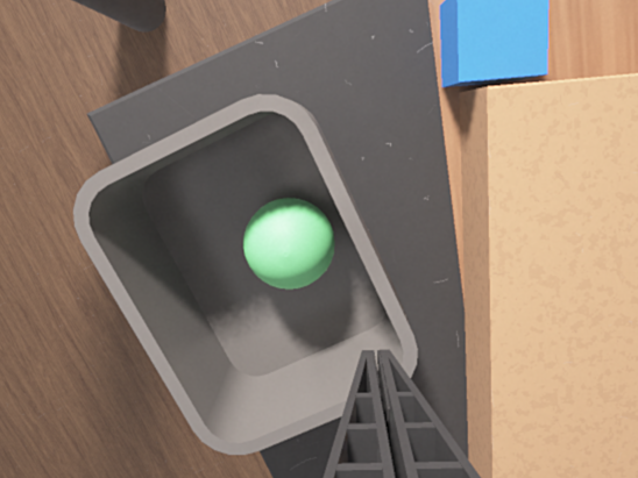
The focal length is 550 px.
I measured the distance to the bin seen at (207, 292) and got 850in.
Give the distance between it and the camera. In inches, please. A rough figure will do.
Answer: About 10in, going by the photo. Is 850in a typo?
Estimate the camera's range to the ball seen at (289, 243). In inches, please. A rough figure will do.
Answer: 9in
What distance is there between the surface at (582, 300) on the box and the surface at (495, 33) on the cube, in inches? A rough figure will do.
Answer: 4in
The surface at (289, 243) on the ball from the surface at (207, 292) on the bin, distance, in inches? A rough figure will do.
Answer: 3in
